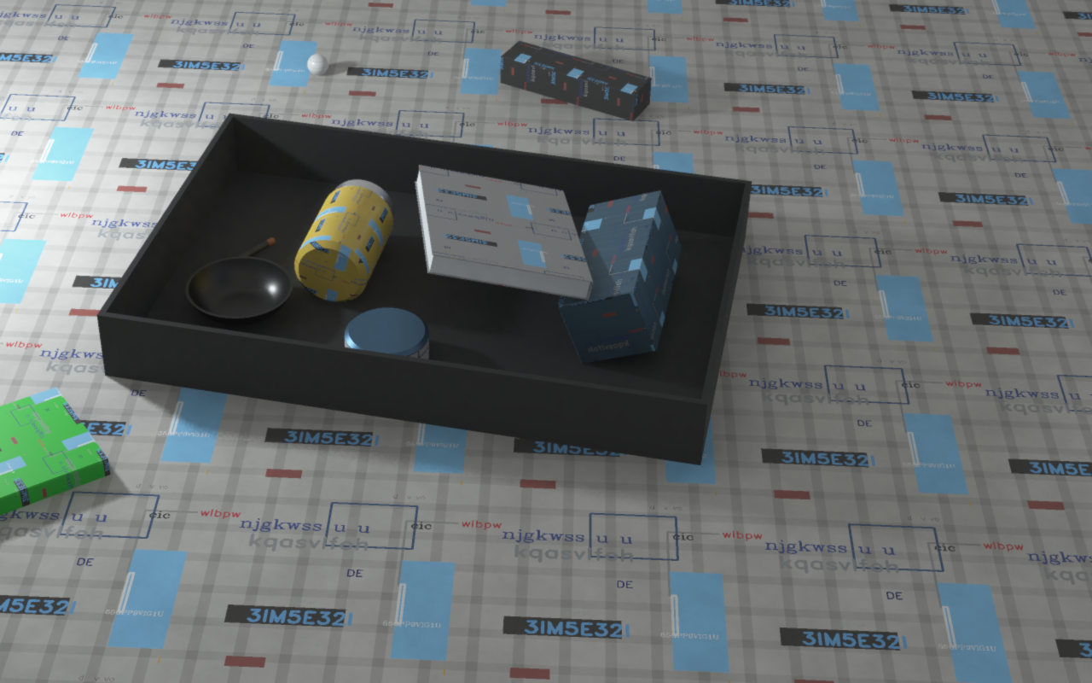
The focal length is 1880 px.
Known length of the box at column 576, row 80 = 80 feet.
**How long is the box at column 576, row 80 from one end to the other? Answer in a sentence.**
I think there's been a mix-up: it looks like 0.6 feet, not 80 feet.

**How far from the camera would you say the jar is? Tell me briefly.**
About 6.4 feet.

